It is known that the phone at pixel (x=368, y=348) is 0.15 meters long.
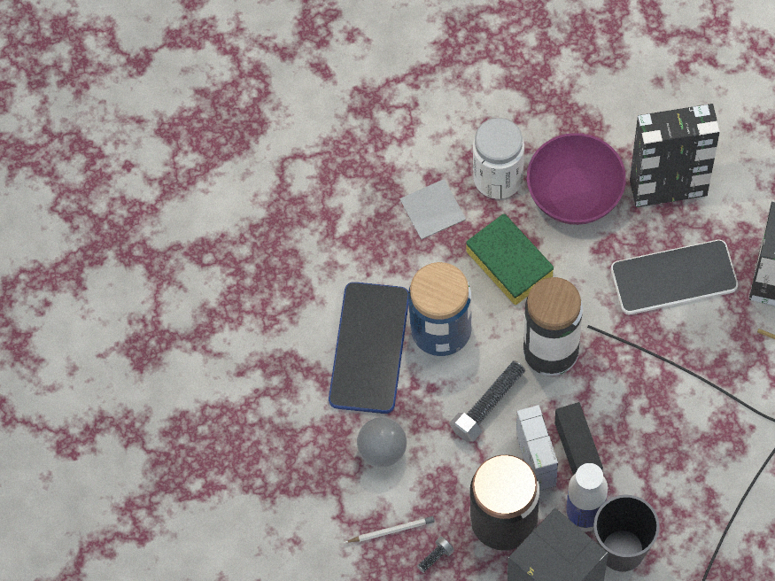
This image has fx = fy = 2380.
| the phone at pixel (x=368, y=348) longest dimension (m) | 0.15 |
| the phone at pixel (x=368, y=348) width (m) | 0.07 |
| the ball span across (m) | 0.05 |
